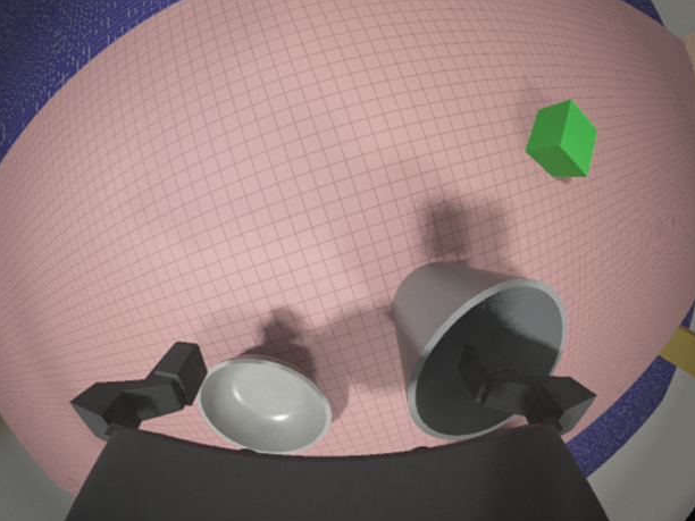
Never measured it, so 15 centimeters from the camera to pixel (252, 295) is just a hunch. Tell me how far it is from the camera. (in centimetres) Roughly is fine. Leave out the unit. 16
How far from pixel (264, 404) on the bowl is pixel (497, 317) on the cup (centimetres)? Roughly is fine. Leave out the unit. 16
